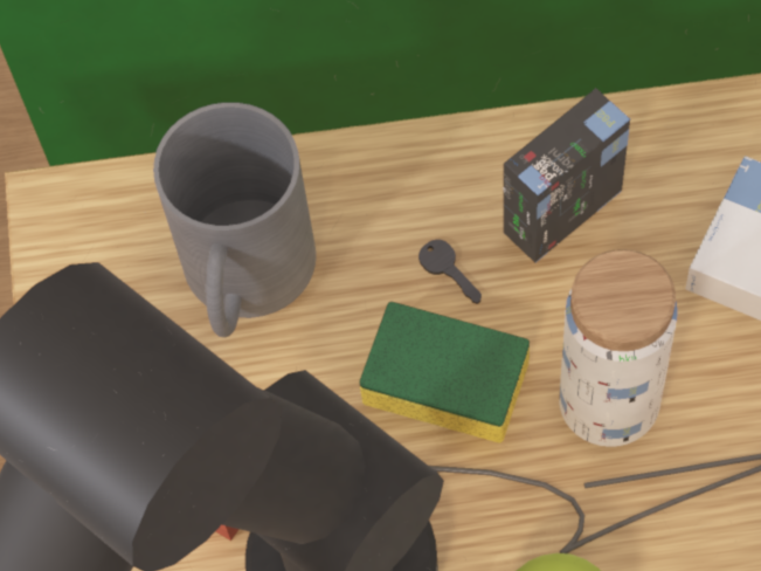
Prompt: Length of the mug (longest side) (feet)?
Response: 0.4 feet.

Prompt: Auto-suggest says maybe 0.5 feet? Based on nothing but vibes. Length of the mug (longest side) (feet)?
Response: 0.4 feet.

